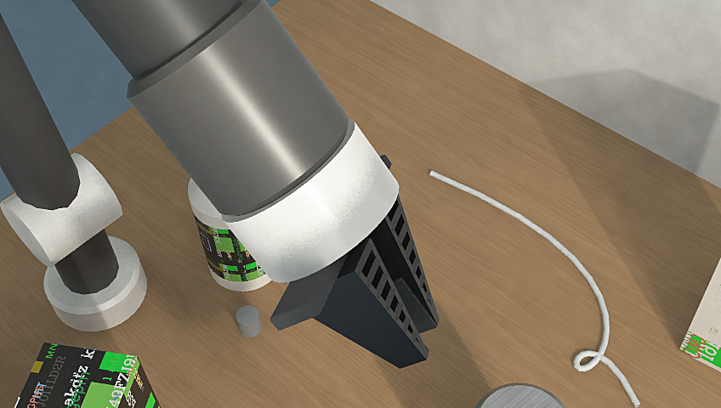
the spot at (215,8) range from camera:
31 cm.
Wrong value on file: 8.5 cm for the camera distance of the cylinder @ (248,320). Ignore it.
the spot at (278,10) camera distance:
104.2 cm.
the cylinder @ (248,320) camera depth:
76.5 cm.
